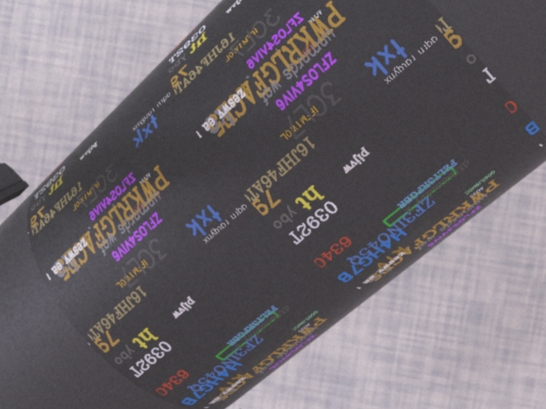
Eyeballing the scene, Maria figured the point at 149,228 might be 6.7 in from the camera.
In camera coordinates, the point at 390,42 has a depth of 6.3 in.
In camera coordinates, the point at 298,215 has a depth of 6.9 in.
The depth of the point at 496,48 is 6.2 in.
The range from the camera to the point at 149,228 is 7.2 in.
